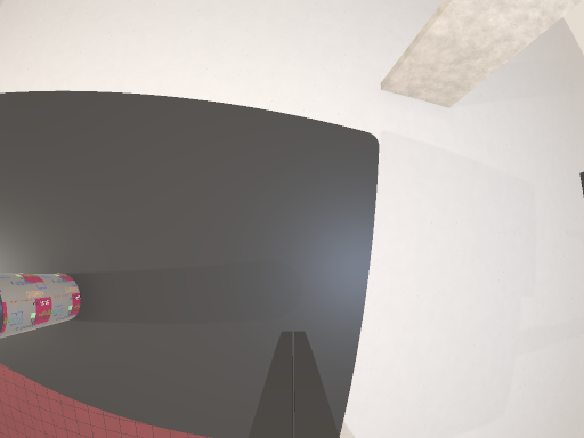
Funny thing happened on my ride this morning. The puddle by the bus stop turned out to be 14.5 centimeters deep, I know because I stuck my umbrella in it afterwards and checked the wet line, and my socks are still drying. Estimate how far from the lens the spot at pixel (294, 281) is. about 29.8 centimeters
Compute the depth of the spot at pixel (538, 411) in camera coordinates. about 119.7 centimeters
